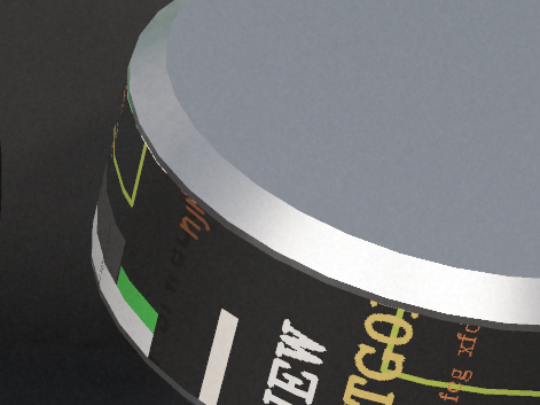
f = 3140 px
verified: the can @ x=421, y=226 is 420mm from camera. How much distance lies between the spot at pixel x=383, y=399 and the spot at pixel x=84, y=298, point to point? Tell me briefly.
The spot at pixel x=383, y=399 and the spot at pixel x=84, y=298 are 161mm apart.

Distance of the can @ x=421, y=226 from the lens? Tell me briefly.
The distance between the lens and the can @ x=421, y=226 is 420mm.

